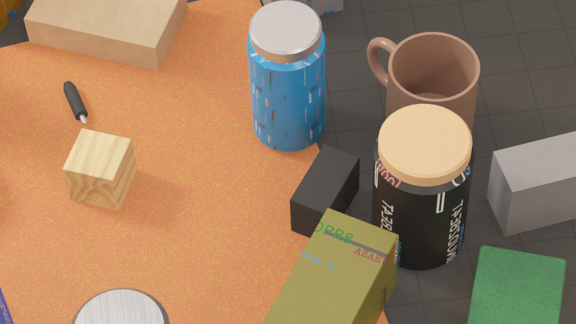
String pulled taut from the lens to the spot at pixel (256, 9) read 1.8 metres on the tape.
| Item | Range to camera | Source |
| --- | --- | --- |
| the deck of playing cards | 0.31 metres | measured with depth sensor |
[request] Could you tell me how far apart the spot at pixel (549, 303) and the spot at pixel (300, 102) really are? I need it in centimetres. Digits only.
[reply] 35.5
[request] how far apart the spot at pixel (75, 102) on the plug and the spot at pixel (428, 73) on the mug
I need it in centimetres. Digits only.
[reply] 42.8
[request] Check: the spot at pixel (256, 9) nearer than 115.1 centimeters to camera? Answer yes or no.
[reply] no
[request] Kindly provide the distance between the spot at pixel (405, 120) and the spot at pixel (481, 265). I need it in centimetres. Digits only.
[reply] 18.8
